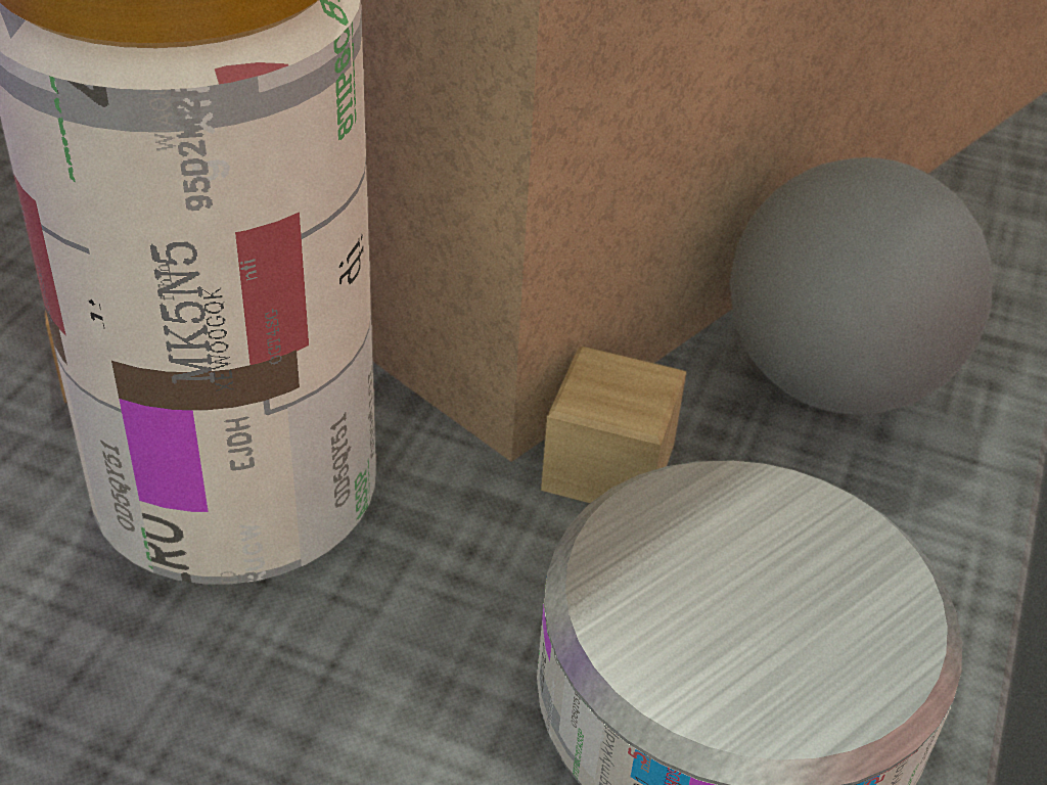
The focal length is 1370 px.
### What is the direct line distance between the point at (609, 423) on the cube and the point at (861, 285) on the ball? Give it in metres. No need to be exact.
roughly 0.07 m

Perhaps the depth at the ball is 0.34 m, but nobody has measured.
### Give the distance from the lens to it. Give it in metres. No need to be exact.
roughly 0.33 m

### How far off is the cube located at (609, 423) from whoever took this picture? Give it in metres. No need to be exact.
roughly 0.32 m

